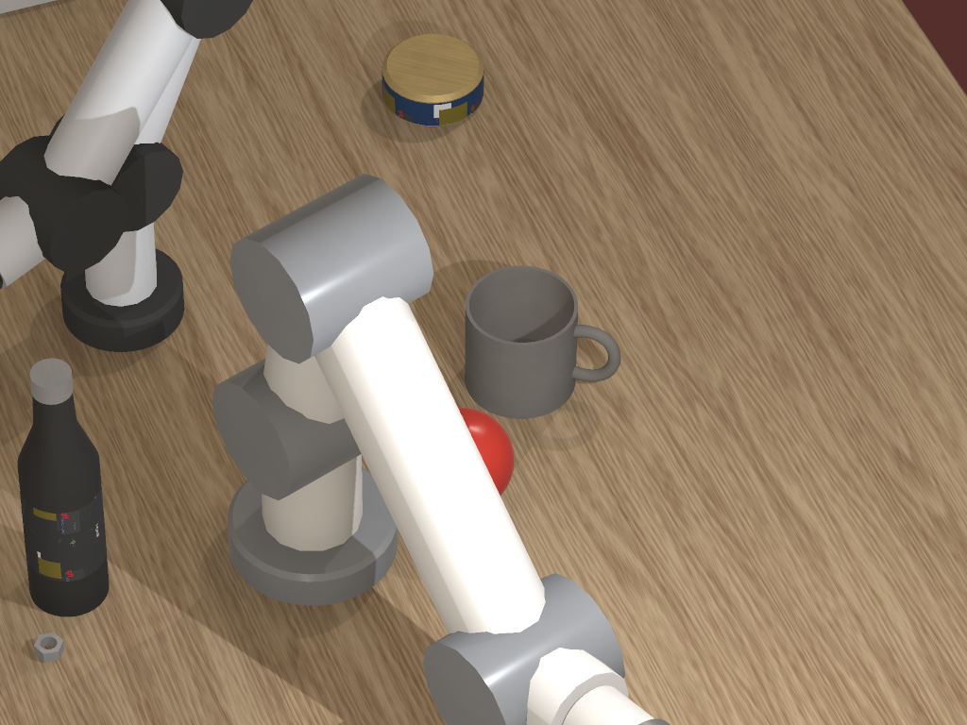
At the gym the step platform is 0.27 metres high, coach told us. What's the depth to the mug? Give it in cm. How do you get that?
Actual size ≈ 10.3 cm
Opposite edges: (464, 375), (577, 308)
Apparent size = sqrt((577 - 464)^2 + (375 - 308)^2) = 131 px
Focal length ≈ 4480 px
Depth = focal length * actual size / apparent size = 4480 * 10.3 / 131 = 352.2 cm
